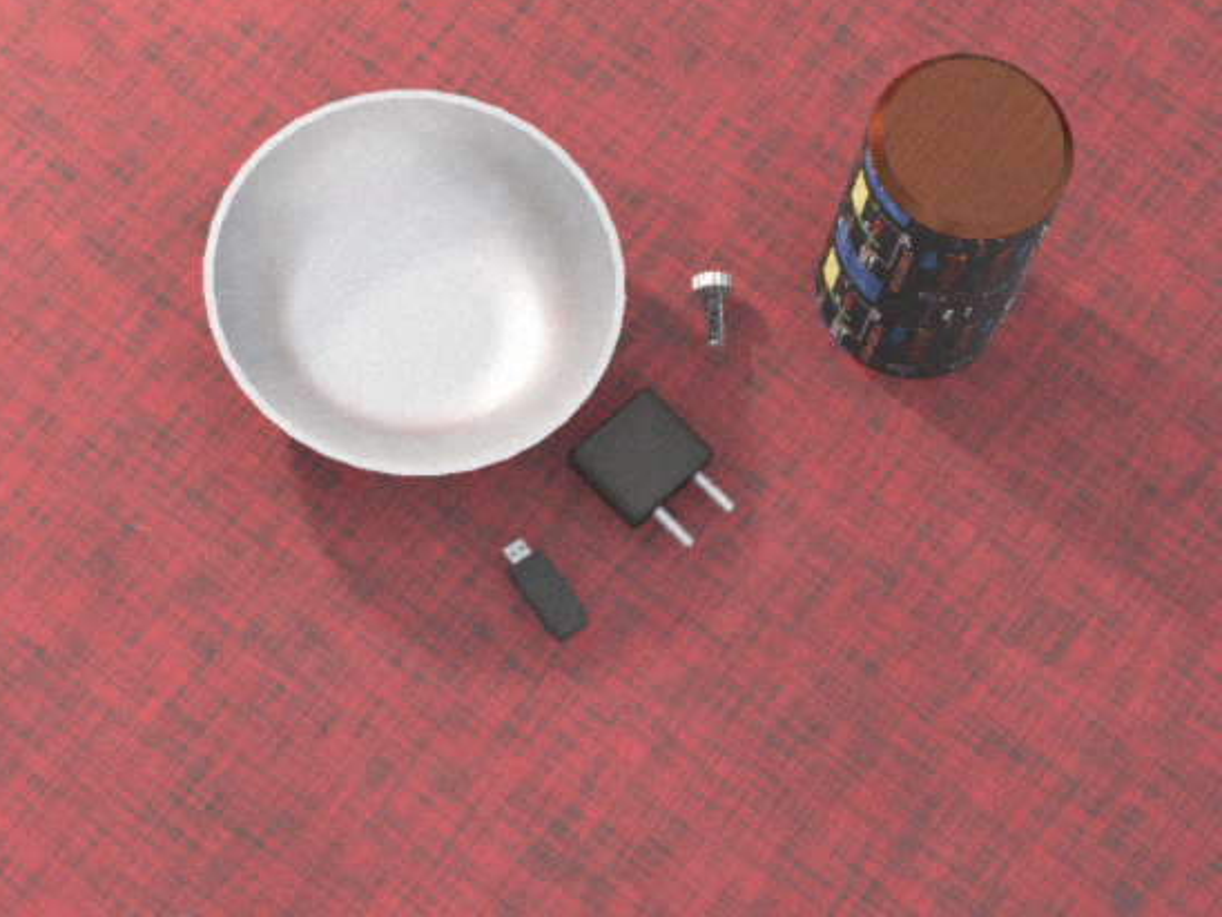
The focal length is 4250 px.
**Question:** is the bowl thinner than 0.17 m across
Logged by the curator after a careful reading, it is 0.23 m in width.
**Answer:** No

